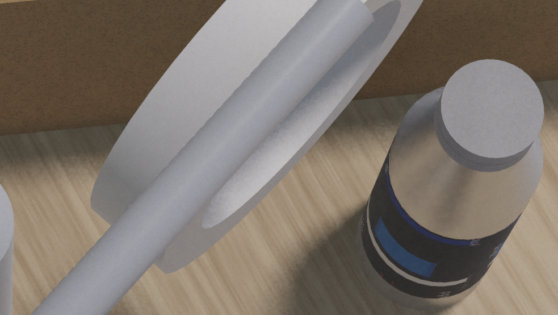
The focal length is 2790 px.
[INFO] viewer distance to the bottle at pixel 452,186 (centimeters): 82
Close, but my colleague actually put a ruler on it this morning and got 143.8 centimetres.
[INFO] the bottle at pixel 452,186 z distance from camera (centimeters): 143.8
